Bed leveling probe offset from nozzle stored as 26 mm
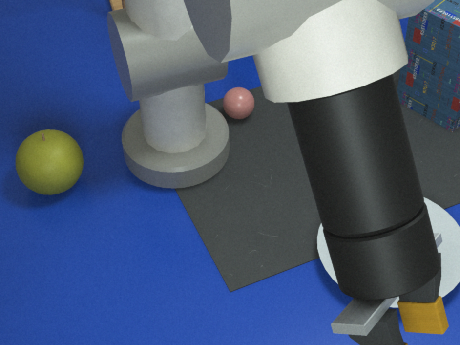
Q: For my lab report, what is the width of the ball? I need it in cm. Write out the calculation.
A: Distance: about 102.4 cm
Opposite edges: (222, 103), (254, 103)
Span in the image = 254 - 222 = 32 px
Focal length: about 830 px
Physical span = distance * span in the image / focal length = 102.4 * 32 / 830 = 3.9 cm
